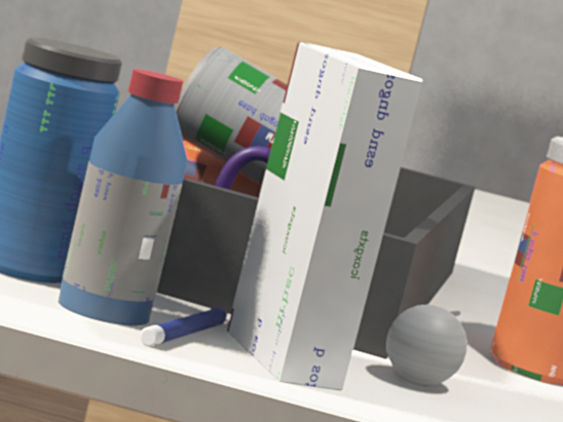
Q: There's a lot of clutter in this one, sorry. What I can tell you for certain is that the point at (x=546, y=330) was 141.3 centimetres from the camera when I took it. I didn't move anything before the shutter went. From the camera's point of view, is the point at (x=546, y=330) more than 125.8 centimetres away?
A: Yes
